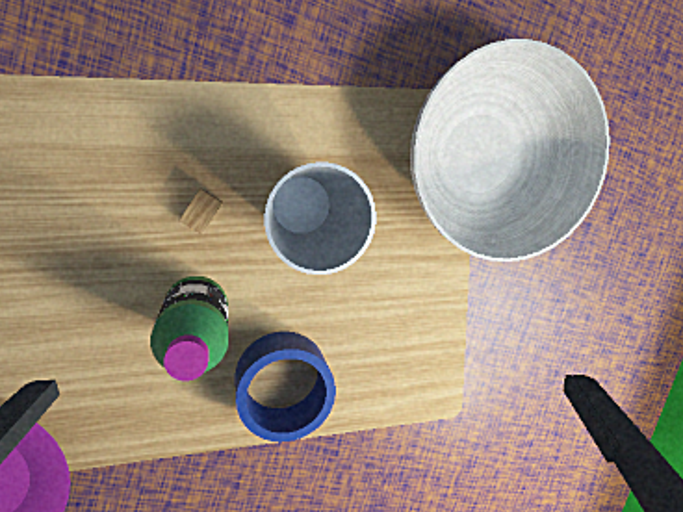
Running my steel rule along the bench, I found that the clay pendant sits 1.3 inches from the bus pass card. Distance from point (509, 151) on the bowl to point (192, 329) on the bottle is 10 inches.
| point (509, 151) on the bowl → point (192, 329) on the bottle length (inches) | 10 |
